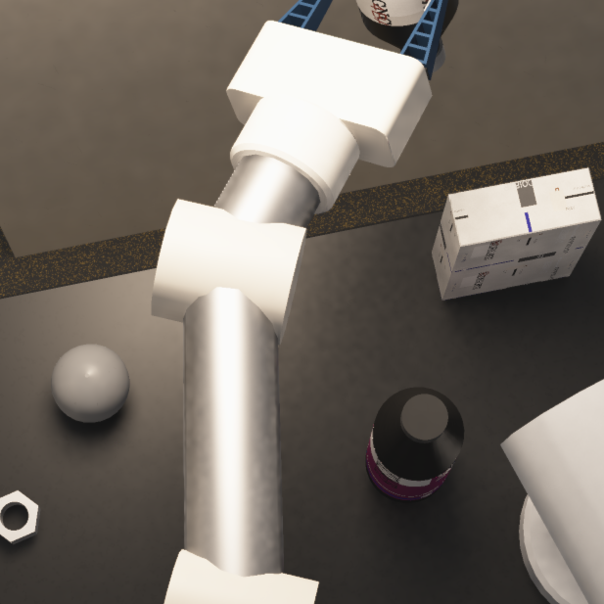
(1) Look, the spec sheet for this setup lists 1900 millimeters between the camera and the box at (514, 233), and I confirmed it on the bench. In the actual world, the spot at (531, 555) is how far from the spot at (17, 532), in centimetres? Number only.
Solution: 49
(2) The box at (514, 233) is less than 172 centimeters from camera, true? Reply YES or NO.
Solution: NO
